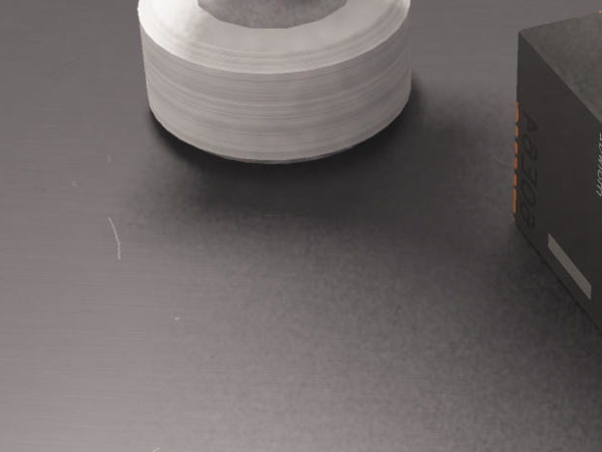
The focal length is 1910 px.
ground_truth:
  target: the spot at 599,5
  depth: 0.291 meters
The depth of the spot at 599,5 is 0.291 meters.
